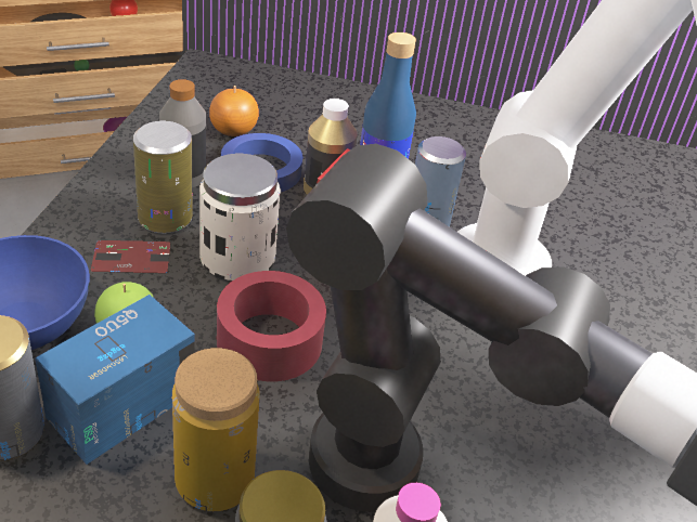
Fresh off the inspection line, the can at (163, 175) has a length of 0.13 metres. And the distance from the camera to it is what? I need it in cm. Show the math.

Physical size ~ 13.0 cm (given)
Endpoints: (162, 121), (162, 233)
Apparent size = 233 - 121 = 112 px
Focal length ~ 840 px
Distance from the camera = focal length * physical size / apparent size = 840 * 13.0 / 112 = 97.5 cm
